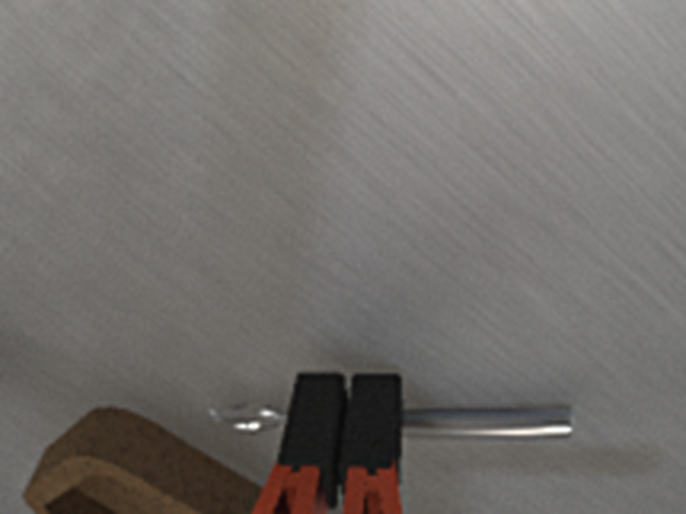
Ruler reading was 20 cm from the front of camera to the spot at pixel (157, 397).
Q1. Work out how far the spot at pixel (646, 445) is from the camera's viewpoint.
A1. 17.1 cm

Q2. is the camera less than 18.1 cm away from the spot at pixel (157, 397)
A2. no

